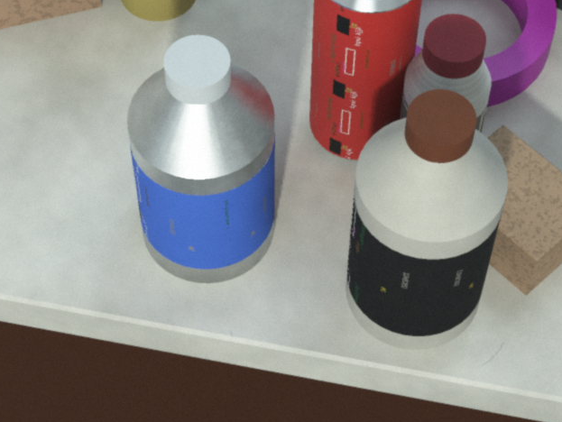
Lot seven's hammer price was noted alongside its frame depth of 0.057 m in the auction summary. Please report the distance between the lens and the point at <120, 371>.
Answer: 1.744 m
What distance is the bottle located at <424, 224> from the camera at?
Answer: 0.644 m
